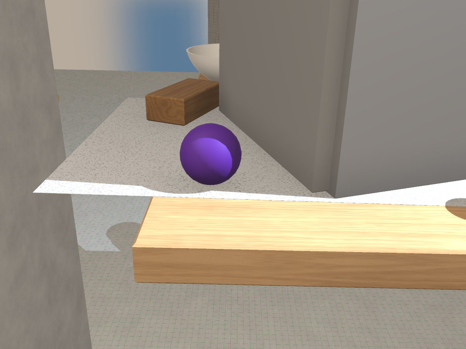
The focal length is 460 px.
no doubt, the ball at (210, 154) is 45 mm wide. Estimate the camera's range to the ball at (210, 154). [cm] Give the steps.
Real size ≈ 4.5 cm (given)
Edges: (179, 154), (241, 154)
Size in the image = 241 - 179 = 62 px
Depth = focal length * real size / size in the image = 460 * 4.5 / 62 = 33.4 cm
